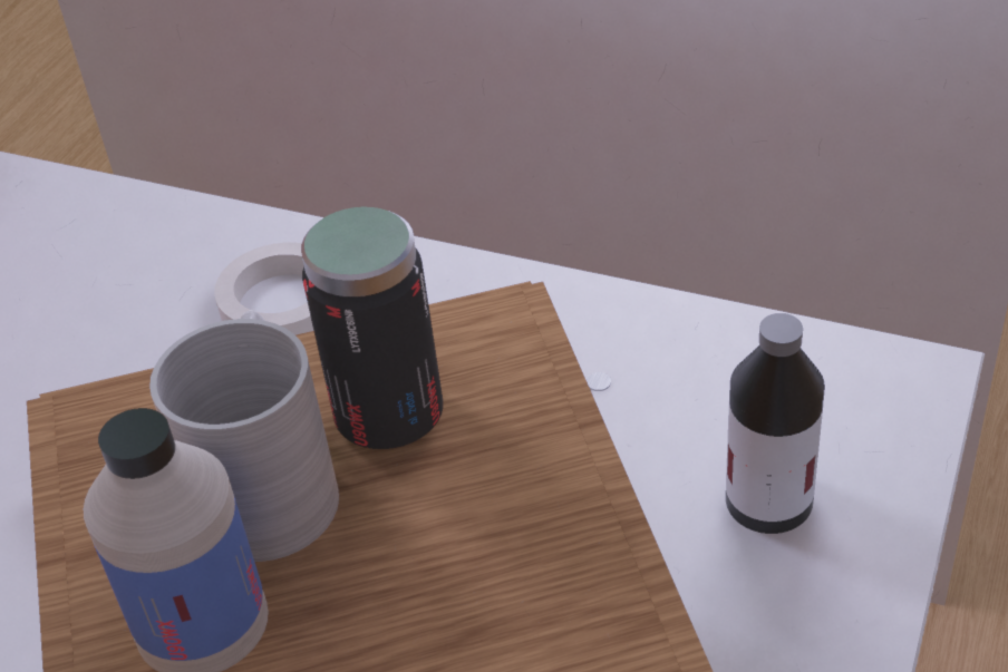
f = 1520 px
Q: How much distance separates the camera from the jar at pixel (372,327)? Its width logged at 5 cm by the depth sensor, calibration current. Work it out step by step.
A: Actual size ~ 5.0 cm (given)
Edge pixels: (316, 339), (430, 316)
Size in the image = sqrt((430 - 316)**2 + (339 - 316)**2) = 116 px
Depth = focal length * actual size / size in the image = 1520 * 5.0 / 116 = 65.5 cm
